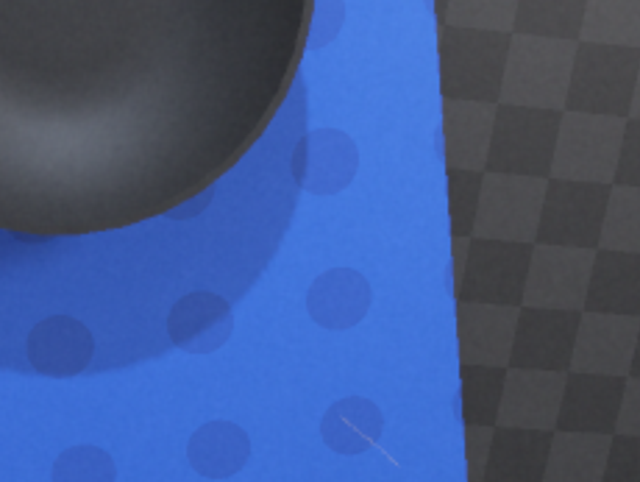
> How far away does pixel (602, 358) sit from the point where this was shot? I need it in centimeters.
Relative to the camera, pixel (602, 358) sits at a depth of 46 cm.
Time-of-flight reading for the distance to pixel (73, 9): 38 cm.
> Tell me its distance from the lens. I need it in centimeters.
Pixel (73, 9) has a depth from the camera of 38 cm.
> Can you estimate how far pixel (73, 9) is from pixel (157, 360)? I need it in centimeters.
Measured point to point, pixel (157, 360) and pixel (73, 9) are 12 cm apart.
